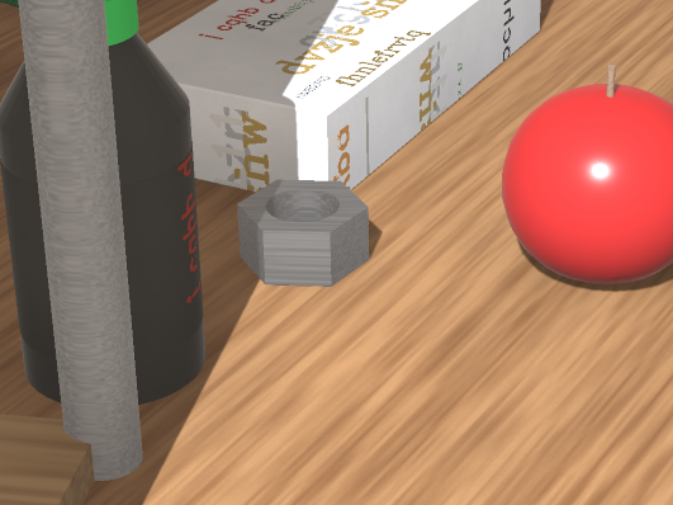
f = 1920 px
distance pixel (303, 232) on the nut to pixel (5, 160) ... 11.6 centimetres.
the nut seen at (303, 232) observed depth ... 62.9 centimetres.
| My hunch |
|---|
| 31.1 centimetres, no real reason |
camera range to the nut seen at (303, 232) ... 62.9 centimetres.
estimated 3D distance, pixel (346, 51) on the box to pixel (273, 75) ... 3.5 centimetres.
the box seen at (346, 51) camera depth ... 72.1 centimetres.
